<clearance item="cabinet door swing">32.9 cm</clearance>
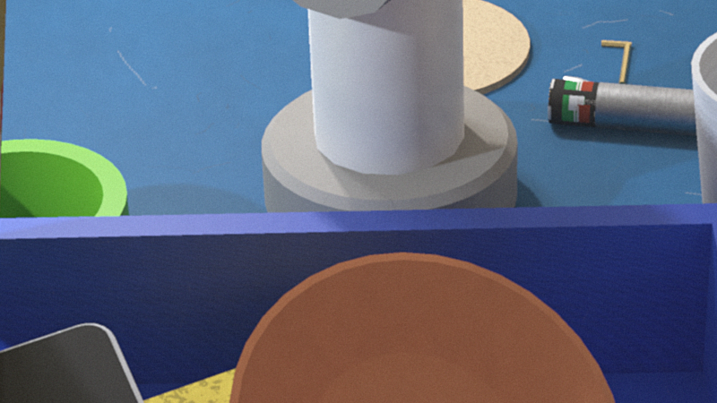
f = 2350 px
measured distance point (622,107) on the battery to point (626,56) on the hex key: 6.9 cm
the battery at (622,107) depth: 107.8 cm
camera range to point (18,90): 113.9 cm
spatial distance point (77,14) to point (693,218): 41.7 cm
